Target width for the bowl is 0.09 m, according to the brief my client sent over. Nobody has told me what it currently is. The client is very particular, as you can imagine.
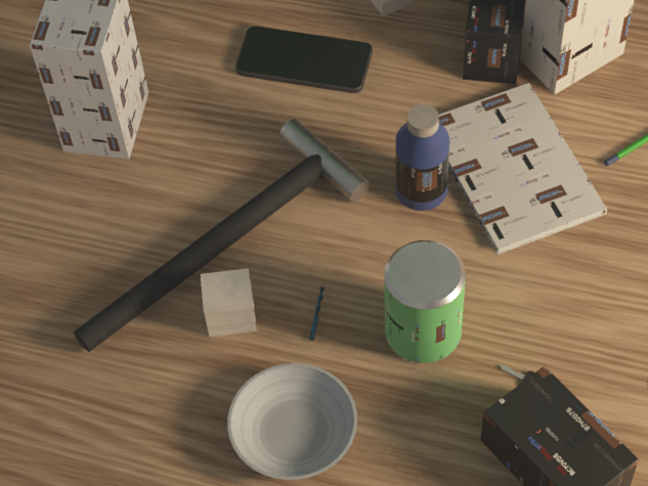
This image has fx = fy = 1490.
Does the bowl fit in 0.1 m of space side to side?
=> No.
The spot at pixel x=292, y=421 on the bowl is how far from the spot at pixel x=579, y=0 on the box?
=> Approximately 0.51 m.
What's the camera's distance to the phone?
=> Maybe 1.61 m.
